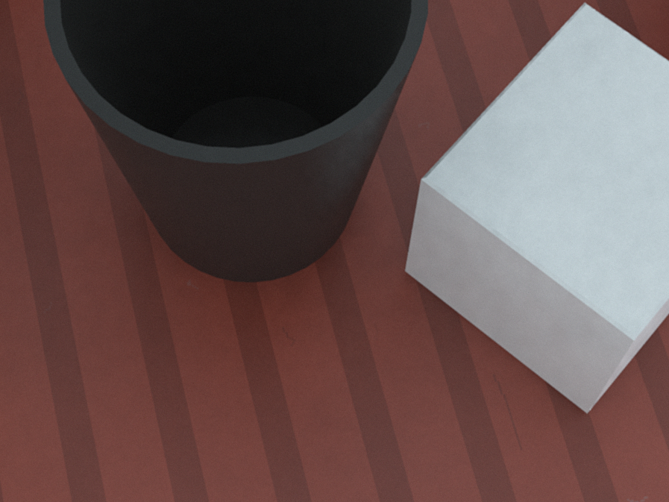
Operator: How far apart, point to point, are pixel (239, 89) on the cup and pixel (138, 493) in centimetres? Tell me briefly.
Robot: About 9.6 centimeters, straight-line.
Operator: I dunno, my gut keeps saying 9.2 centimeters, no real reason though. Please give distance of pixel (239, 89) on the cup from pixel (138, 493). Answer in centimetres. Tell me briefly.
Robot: Roughly 9.6 centimeters in a straight line.
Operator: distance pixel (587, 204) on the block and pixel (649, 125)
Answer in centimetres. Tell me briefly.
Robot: Straight line: 2.2 centimeters.
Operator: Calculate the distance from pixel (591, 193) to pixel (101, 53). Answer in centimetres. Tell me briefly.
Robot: That's roughly 10 centimeters.
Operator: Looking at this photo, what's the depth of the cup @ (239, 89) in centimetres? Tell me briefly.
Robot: About 33.1 centimeters.
